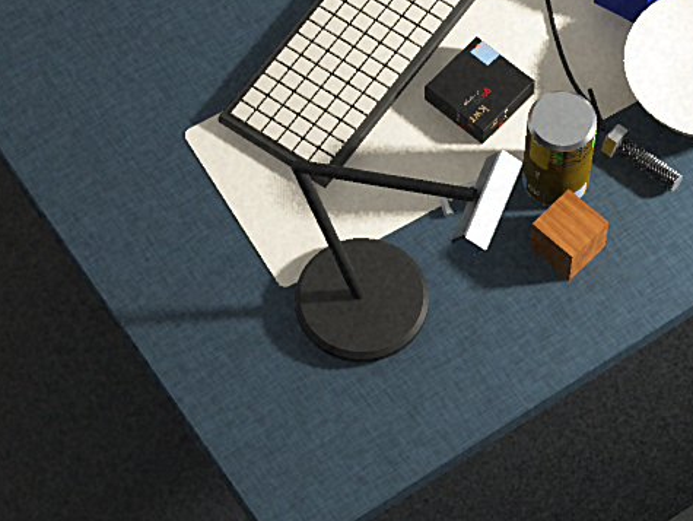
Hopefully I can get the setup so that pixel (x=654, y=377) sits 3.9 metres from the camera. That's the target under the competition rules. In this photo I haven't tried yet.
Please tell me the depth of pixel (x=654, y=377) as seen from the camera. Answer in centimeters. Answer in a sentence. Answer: Pixel (x=654, y=377) has a depth from the camera of 332 cm.
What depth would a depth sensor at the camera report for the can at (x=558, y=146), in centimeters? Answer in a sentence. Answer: In camera coordinates, the can at (x=558, y=146) has a depth of 263 cm.
